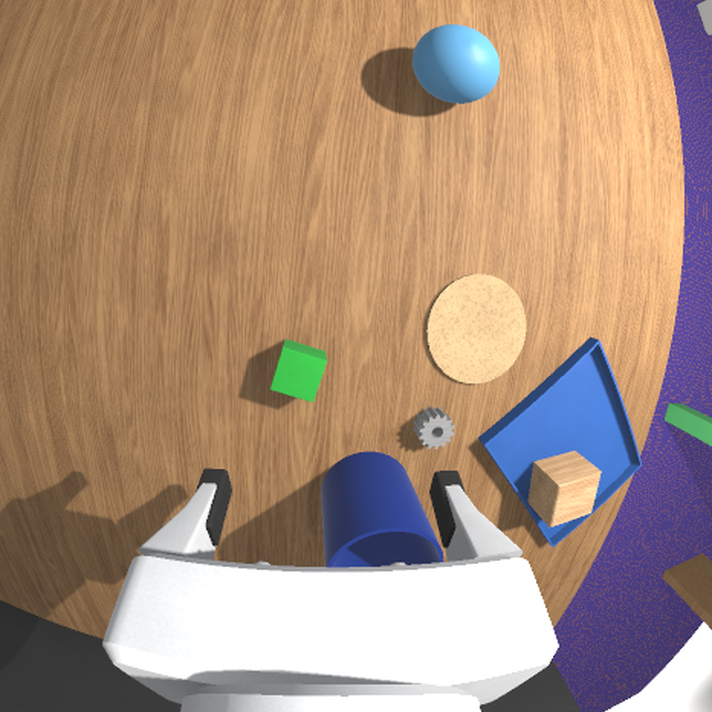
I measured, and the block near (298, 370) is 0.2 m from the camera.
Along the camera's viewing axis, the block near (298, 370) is 0.2 m out.
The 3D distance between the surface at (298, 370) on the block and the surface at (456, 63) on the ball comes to 0.19 m.
